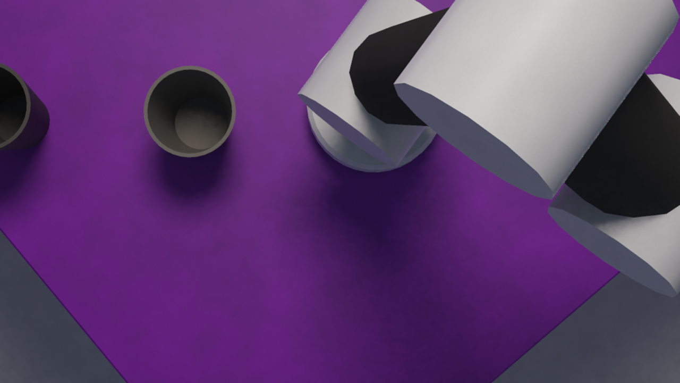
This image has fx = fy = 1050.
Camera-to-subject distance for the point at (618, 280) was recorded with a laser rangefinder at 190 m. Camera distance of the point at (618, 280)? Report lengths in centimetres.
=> That 190 m doesn't fit this picture. I'd estimate 185.2 centimetres.
